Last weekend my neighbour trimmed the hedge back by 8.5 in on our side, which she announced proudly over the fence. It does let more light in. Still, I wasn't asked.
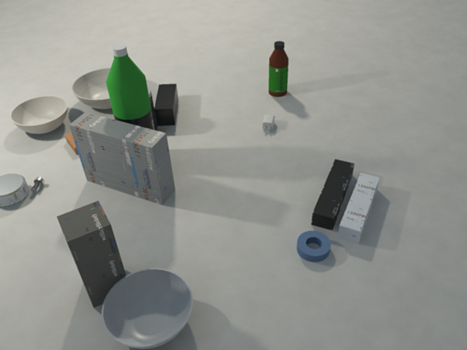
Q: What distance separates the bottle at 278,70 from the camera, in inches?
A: 52.6
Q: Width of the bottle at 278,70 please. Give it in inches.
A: 2.1
